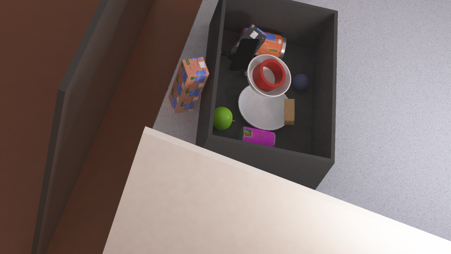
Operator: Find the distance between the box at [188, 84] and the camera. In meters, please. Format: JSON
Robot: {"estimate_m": 2.86}
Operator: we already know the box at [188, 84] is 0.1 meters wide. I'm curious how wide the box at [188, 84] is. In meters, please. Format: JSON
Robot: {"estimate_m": 0.1}
